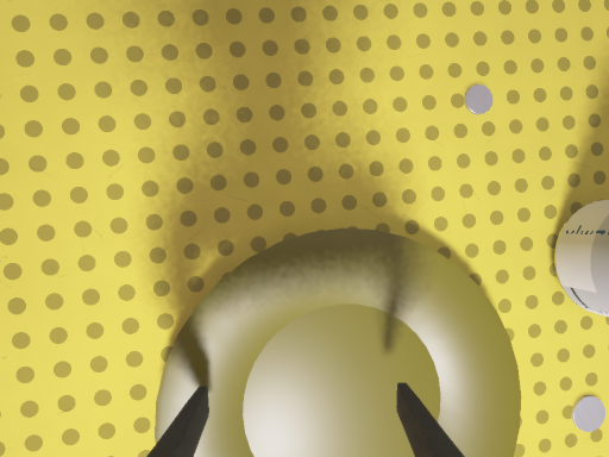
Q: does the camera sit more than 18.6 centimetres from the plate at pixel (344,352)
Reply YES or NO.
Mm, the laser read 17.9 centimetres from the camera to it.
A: NO.
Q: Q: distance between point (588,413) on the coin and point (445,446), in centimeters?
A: 15.4
